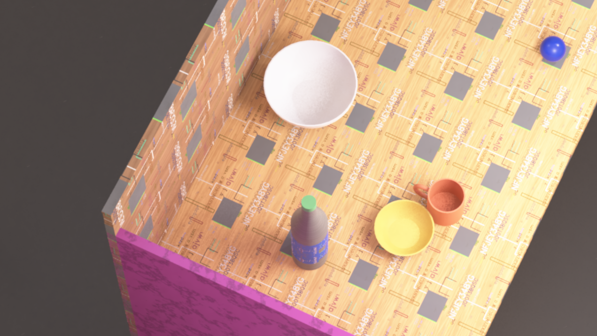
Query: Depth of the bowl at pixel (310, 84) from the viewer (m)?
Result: 5.44 metres
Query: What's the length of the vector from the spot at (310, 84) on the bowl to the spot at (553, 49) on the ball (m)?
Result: 0.52 metres
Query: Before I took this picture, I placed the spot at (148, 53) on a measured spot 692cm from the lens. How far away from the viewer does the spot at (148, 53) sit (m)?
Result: 6.92 metres
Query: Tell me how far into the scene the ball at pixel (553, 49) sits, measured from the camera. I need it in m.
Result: 5.81 metres
